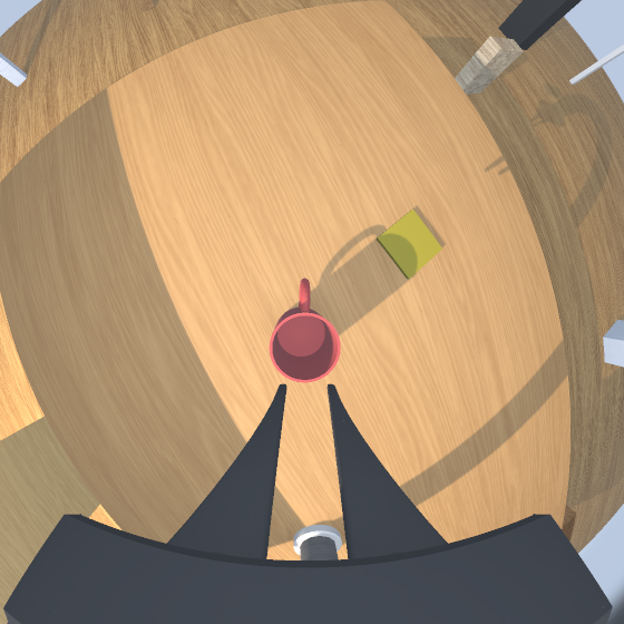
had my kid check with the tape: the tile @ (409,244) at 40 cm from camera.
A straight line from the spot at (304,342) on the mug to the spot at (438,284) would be 22 cm long.
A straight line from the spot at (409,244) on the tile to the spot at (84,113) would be 66 cm long.
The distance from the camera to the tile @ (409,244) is 40 cm.
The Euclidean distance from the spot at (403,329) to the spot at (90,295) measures 50 cm.
